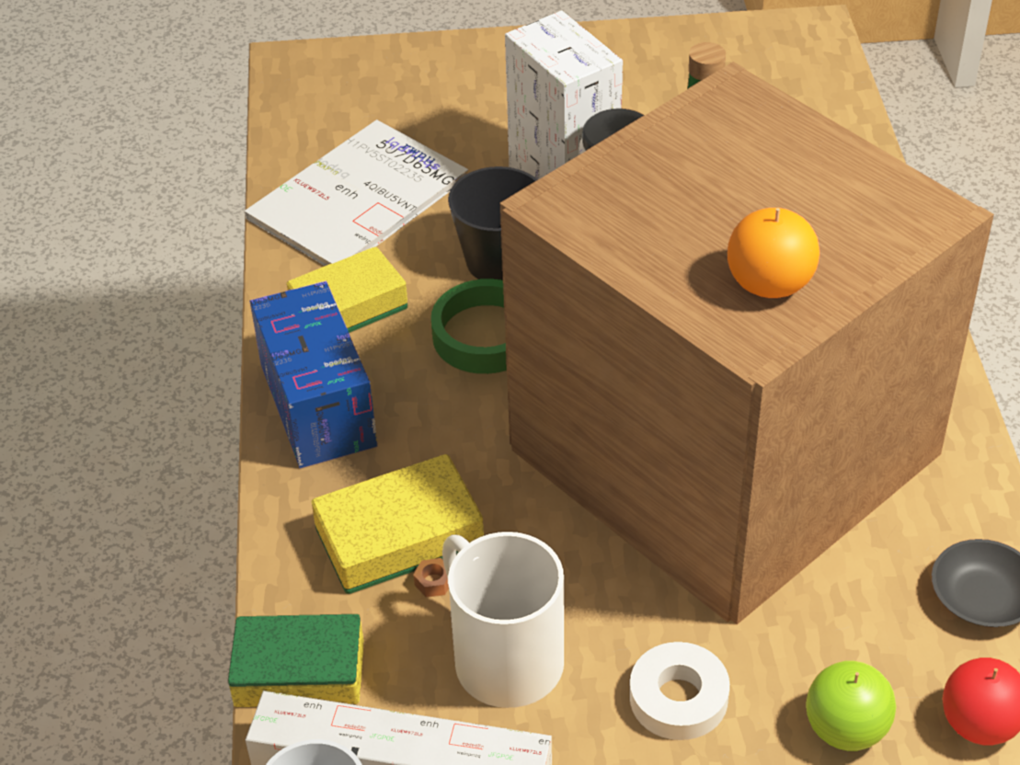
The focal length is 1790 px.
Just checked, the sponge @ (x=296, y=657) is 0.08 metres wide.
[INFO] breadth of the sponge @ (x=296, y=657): 0.08 metres.
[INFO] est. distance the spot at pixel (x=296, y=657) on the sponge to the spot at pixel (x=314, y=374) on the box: 0.32 metres.
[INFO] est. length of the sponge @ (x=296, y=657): 0.12 metres.
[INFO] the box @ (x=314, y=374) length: 0.19 metres.
